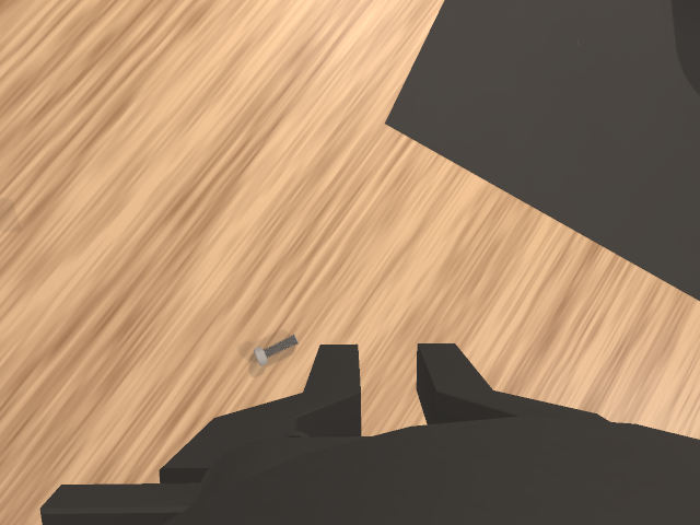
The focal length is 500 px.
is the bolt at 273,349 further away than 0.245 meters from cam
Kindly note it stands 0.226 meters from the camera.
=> No
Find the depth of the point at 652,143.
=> 0.286 meters
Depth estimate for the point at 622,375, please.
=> 0.271 meters
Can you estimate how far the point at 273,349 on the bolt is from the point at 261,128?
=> 0.104 meters
